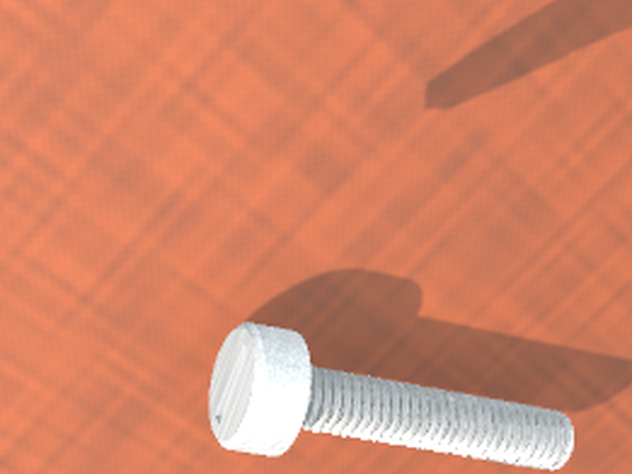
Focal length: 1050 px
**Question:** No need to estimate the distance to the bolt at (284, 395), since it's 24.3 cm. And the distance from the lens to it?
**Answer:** 24.3 cm.

